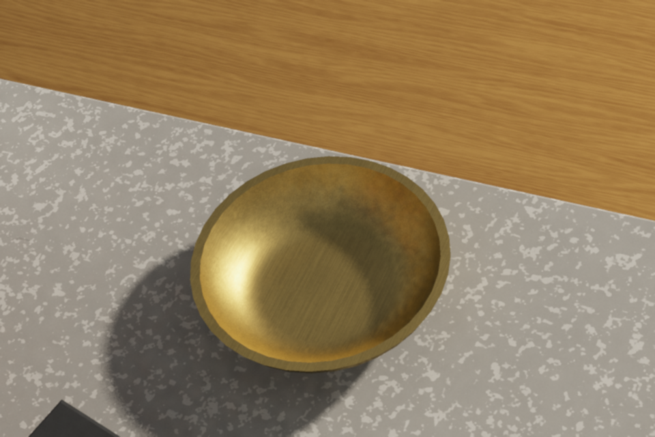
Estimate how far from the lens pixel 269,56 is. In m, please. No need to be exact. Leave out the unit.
1.69
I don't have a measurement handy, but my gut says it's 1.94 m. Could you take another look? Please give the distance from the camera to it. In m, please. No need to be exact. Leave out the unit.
1.69
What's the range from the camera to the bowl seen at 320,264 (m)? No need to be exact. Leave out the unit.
0.51
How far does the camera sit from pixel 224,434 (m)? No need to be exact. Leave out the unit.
0.48
